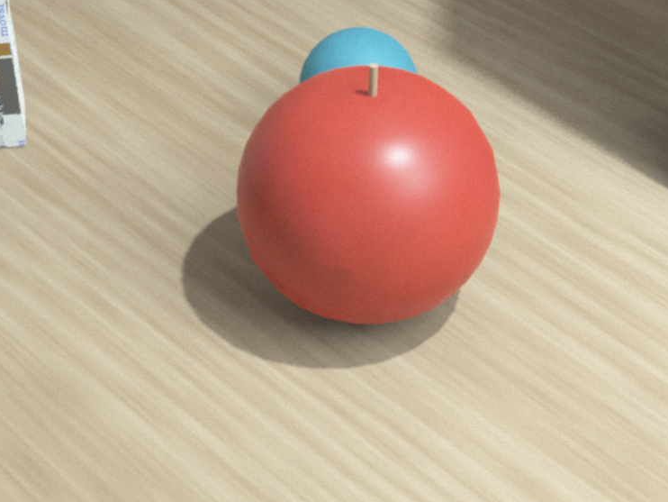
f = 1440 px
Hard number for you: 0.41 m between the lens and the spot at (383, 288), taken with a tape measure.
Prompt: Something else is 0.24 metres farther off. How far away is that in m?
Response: 0.65

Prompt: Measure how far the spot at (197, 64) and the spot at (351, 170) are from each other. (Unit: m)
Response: 0.172

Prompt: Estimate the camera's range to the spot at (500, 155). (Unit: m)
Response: 0.515

